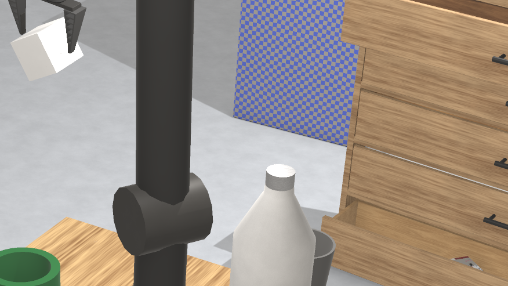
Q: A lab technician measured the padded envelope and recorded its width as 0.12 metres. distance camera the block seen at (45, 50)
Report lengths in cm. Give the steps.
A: Real size ≈ 7.2 cm
Edges: (20, 62), (67, 39)
Apparent size = sqrt((67 - 20)^2 + (62 - 39)^2) = 52 px
Focal length ≈ 1250 px
Distance from the camera = focal length * real size / apparent size = 1250 * 7.2 / 52 = 173.1 cm
